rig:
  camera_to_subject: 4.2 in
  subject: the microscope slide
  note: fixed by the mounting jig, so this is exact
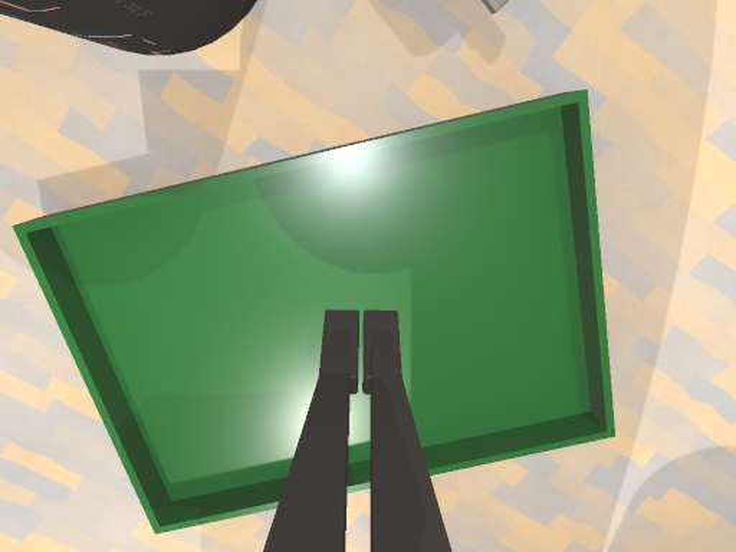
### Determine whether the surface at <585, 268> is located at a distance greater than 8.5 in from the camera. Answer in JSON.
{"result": false}

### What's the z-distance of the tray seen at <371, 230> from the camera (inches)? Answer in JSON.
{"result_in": 6.3}

